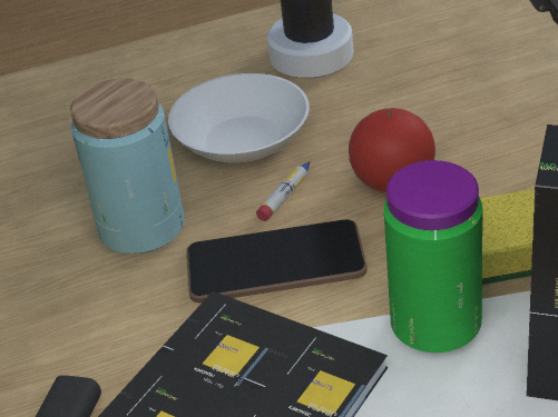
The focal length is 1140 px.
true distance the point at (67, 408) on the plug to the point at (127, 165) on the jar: 8.2 inches
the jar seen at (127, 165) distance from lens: 37.4 inches
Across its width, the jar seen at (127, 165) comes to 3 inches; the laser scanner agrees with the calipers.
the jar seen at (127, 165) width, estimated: 3 inches
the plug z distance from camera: 33.8 inches
